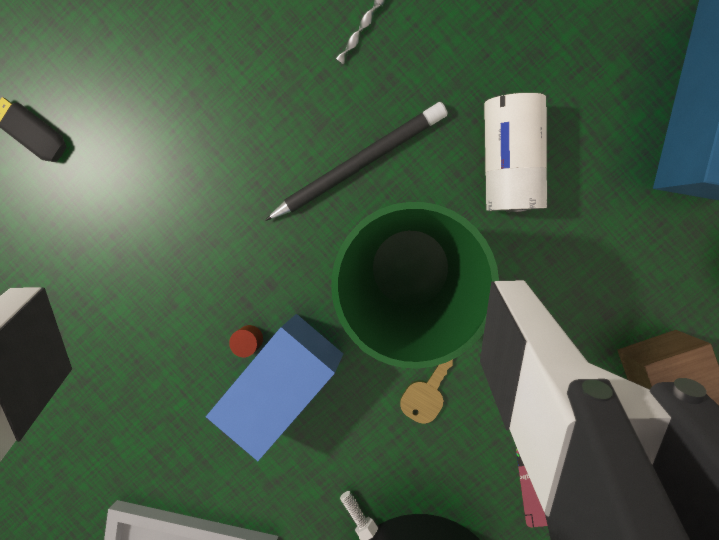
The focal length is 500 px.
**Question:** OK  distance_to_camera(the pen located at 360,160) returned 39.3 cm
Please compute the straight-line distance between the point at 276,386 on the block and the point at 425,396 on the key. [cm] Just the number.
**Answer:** 12.5

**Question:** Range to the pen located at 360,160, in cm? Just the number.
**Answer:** 39.3

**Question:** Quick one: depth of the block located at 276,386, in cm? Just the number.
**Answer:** 37.3

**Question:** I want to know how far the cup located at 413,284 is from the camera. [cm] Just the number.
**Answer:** 40.6

